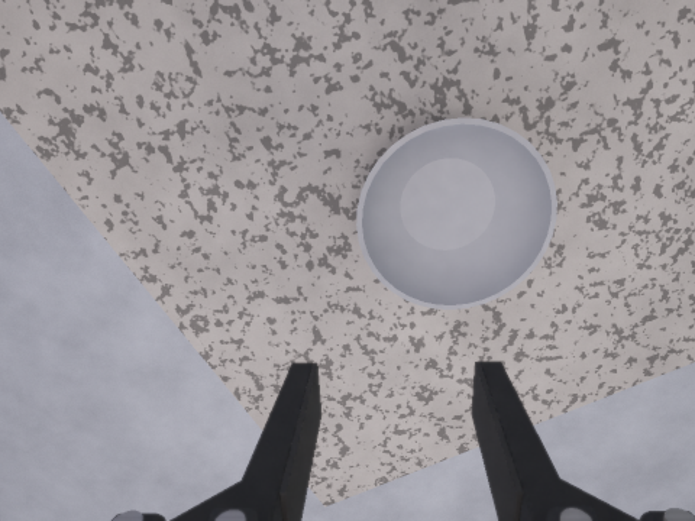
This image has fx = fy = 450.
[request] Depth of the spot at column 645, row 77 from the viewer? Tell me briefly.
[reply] It's roughly 242 millimeters from the lens.
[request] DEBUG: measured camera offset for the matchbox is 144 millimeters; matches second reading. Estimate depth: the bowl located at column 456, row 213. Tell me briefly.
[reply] Looks like 274 millimeters.
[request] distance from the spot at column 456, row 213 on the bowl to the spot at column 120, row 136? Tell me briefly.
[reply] Approximately 199 millimeters.
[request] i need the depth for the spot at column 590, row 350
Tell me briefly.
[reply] Close to 316 millimeters.
